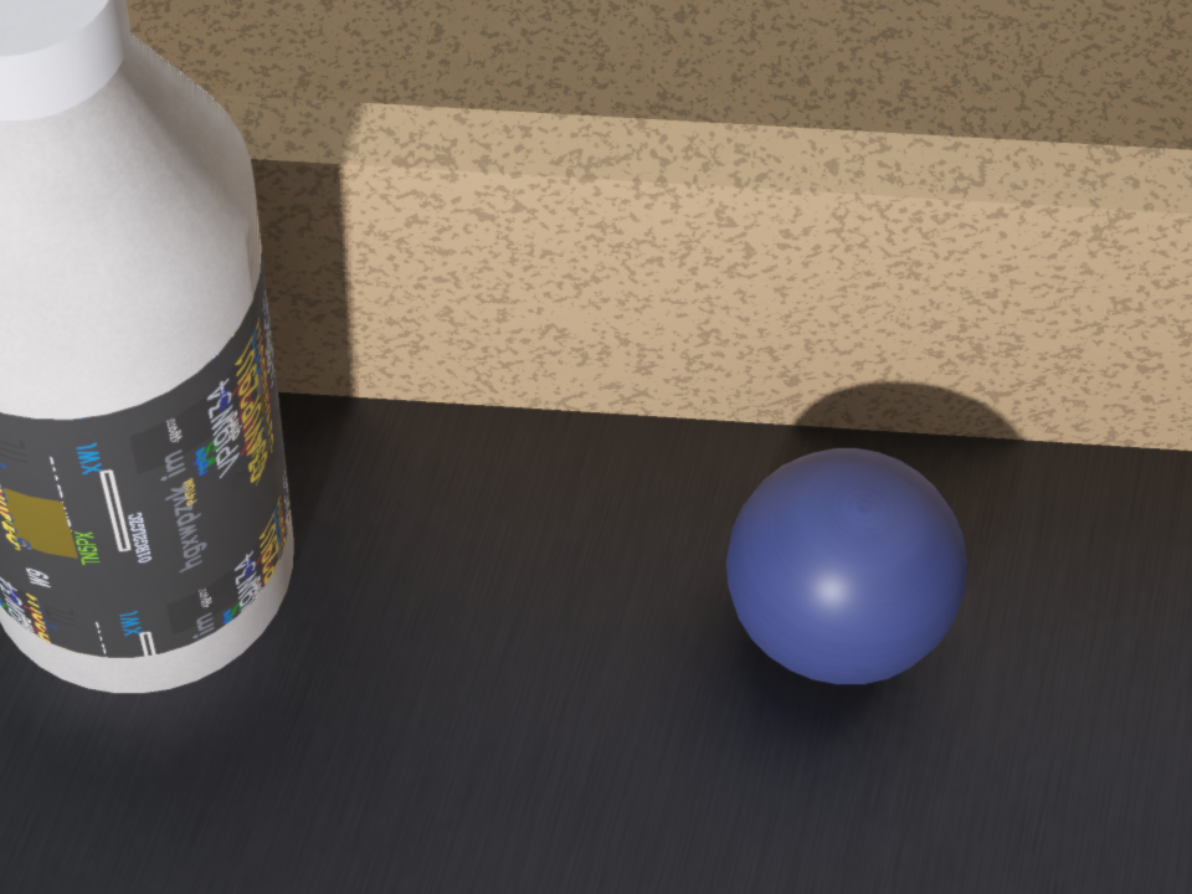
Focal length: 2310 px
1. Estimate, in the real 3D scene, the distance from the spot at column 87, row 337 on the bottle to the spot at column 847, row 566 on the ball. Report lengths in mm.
143 mm
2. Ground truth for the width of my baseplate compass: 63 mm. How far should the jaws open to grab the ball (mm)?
42 mm
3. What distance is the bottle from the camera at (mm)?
334 mm
